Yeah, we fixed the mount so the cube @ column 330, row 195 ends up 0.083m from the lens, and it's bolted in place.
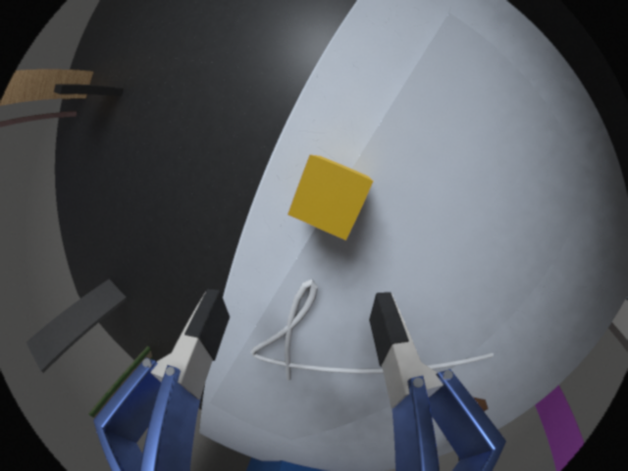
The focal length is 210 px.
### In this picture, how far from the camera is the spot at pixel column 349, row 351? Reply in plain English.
The spot at pixel column 349, row 351 sits 0.148m from the camera.

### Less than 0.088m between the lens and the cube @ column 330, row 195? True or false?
true

